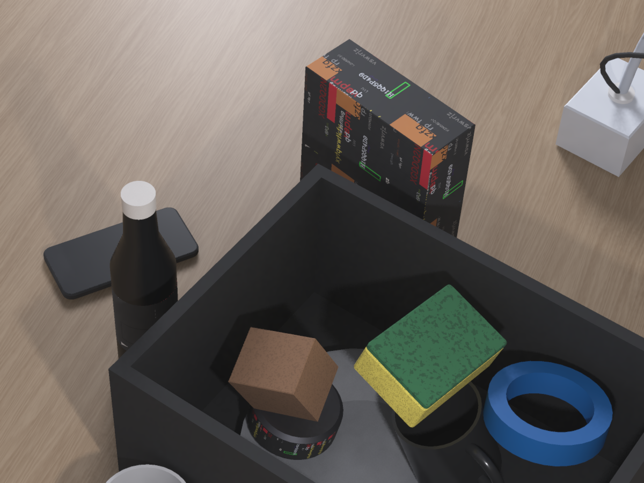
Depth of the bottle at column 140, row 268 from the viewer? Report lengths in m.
~1.34 m
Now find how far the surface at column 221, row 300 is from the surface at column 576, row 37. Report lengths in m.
~0.68 m
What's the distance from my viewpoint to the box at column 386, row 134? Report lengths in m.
~1.43 m
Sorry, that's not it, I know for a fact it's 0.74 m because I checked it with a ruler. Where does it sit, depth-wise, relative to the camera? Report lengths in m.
0.74 m
